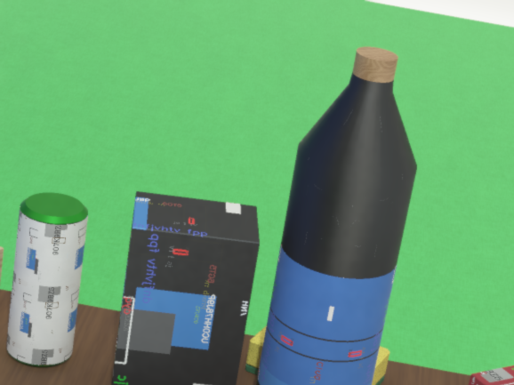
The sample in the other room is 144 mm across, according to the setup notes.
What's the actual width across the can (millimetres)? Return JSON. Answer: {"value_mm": 51}
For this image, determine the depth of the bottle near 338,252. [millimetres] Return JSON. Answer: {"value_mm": 1051}
